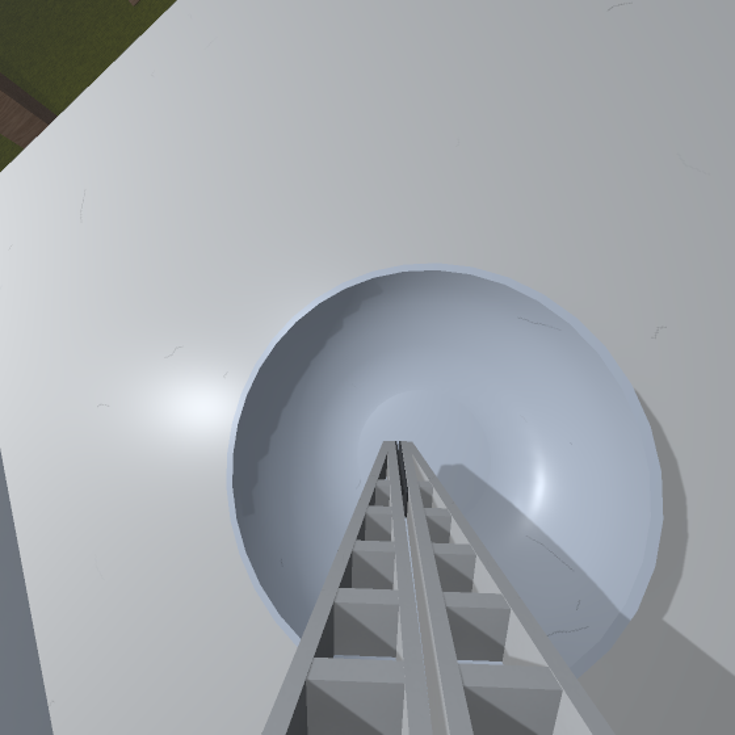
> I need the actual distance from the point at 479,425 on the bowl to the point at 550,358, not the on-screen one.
42 mm
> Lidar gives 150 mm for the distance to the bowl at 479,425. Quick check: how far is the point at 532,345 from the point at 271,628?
175 mm
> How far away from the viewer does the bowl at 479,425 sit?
150 mm
